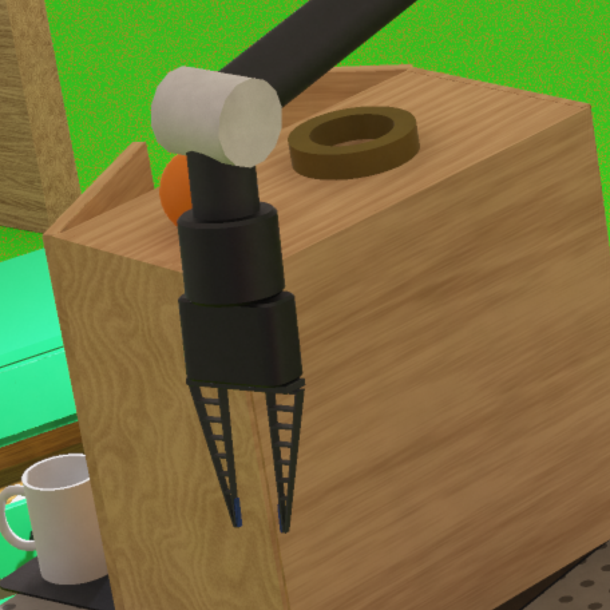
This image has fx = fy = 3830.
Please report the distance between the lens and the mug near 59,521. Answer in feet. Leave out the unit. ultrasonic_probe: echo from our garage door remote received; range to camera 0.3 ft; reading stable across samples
11.8
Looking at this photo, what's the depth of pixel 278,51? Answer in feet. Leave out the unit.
9
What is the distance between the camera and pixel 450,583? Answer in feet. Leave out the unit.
11.1
